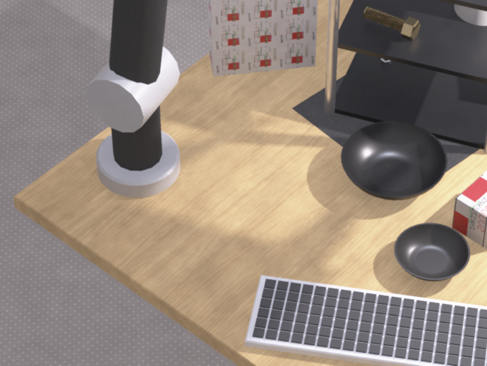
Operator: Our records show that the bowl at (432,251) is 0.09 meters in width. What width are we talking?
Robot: That's given as 0.09 meters.
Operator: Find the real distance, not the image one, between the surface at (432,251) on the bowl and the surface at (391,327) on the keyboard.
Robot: Straight line: 0.14 meters.
